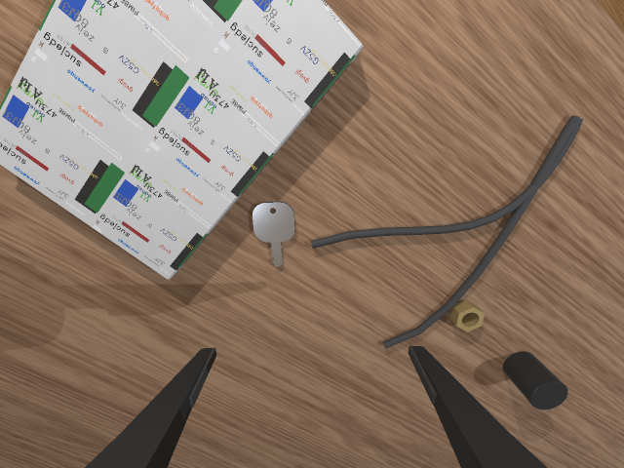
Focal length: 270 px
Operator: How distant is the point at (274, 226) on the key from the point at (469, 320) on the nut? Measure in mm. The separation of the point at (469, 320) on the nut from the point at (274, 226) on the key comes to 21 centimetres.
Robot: 210 mm
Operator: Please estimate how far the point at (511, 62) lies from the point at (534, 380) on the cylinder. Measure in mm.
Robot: 278 mm
